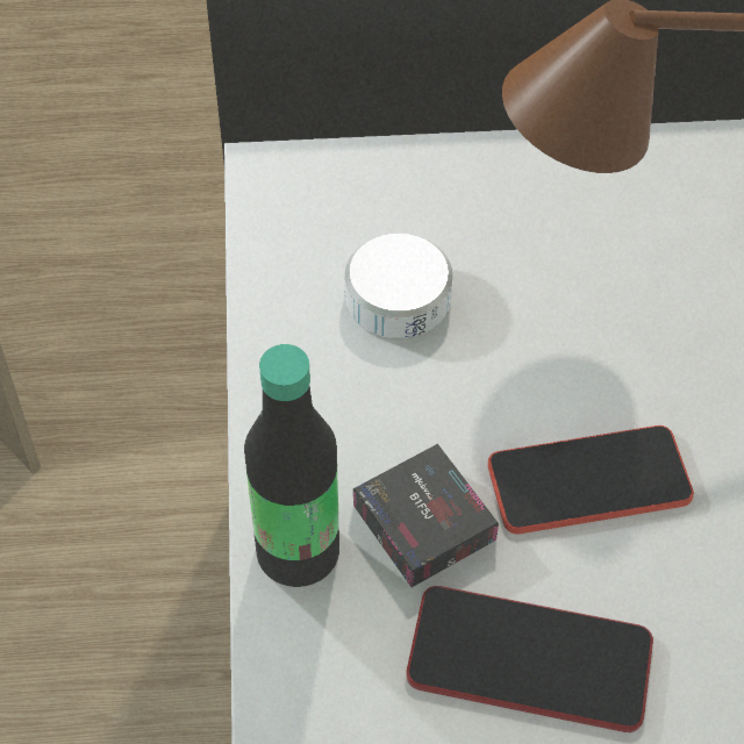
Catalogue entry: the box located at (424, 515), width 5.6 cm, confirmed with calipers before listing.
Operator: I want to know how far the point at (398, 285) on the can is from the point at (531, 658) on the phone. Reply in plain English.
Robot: Straight line: 23.1 cm.
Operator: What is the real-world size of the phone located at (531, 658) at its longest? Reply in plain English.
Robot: 11.8 cm end to end.
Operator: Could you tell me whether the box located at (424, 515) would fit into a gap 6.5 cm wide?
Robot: yes
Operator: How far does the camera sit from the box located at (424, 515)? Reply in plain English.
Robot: It's 80.5 cm away.
